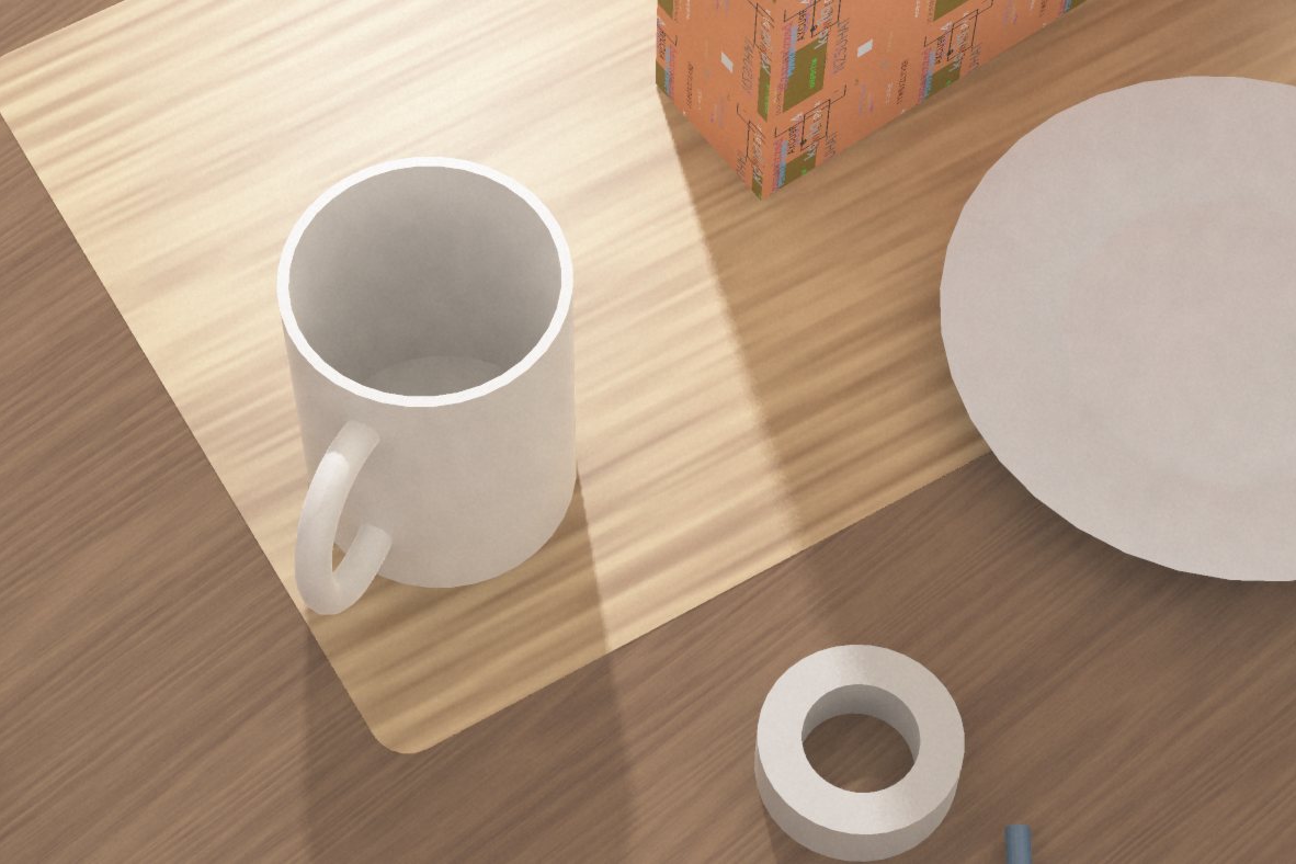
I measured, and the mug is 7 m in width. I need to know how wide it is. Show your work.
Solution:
7 m can't be right, so I'll go by the picture.
Distance from the camera: about 84.5 cm
Edges: (294, 390), (574, 373)
Size in the image = sqrt((574 - 294)^2 + (390 - 373)^2) = 281 px
Focal length: about 3190 px
True size = distance from the camera * size in the image / focal length = 84.5 * 281 / 3190 = 7.4 cm
